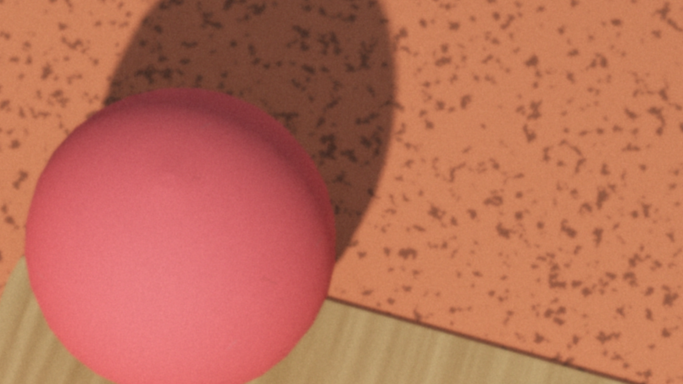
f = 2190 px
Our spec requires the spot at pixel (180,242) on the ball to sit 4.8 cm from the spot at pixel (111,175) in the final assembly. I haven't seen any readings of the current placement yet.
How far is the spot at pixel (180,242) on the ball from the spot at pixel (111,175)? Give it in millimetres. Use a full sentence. A string stretched from the spot at pixel (180,242) on the ball to the spot at pixel (111,175) would measure 17mm.
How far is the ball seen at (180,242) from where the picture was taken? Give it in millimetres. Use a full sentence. Relative to the camera, the ball seen at (180,242) sits at a depth of 373mm.
